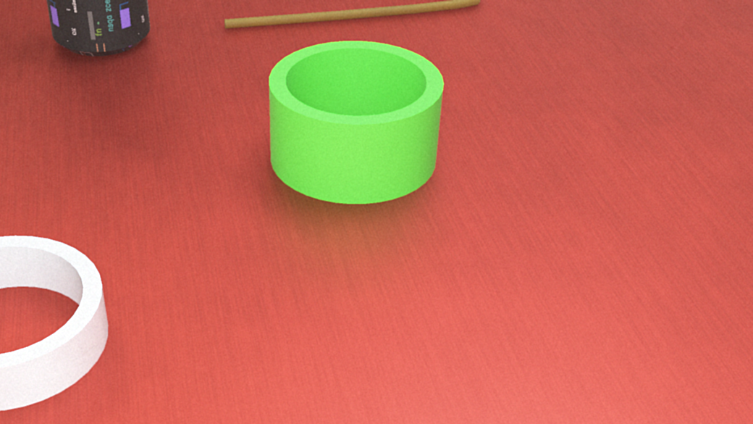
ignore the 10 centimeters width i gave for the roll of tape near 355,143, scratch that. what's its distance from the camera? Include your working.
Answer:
Physical span: about 8.9 cm
Edge pixels: (270, 122), (439, 122)
Span in pixels = 439 - 270 = 169 px
Focal length: about 1040 px
Distance from the camera = focal length * physical span / span in pixels = 1040 * 8.9 / 169 = 54.8 cm
